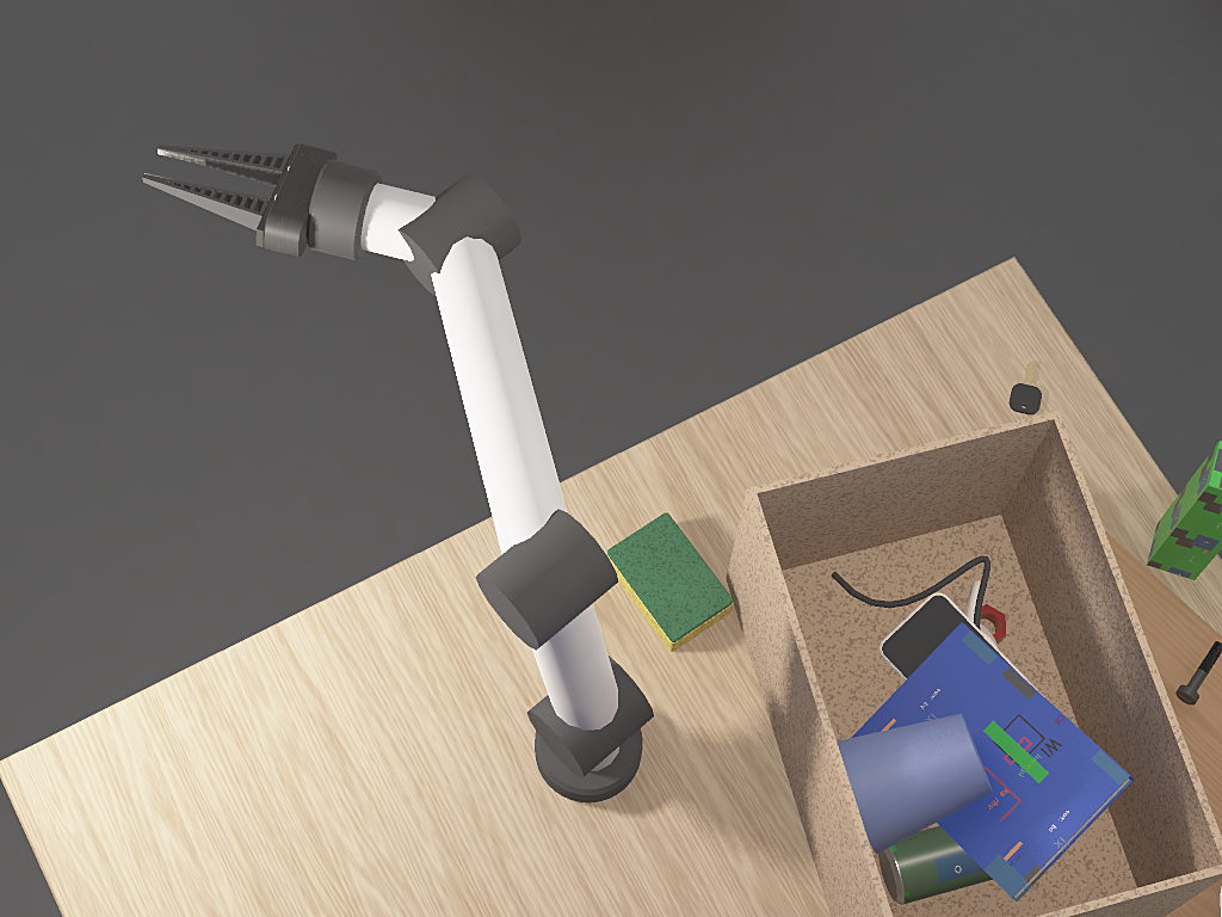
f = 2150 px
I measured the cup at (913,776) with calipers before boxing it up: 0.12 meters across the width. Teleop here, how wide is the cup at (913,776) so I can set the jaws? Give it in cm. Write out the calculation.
Actual span = 12.0 cm, as given
So the width is 12.0 cm.
